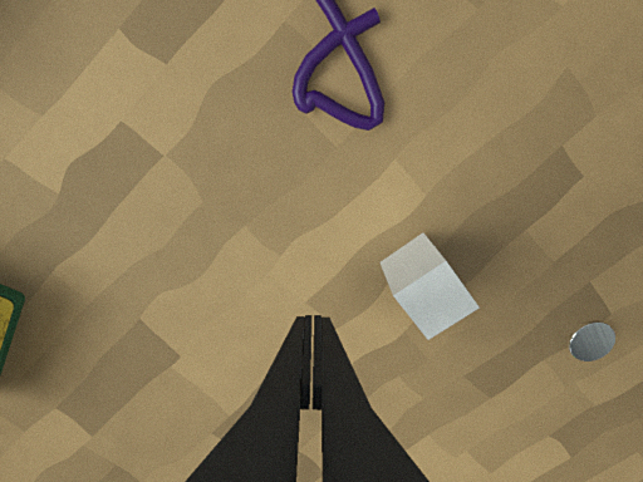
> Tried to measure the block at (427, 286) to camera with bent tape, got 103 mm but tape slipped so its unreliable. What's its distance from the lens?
Close to 136 mm.
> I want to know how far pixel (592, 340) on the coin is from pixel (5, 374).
Approximately 260 mm.
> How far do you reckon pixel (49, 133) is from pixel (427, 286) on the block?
Approximately 144 mm.
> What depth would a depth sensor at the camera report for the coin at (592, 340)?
Its depth is about 177 mm.
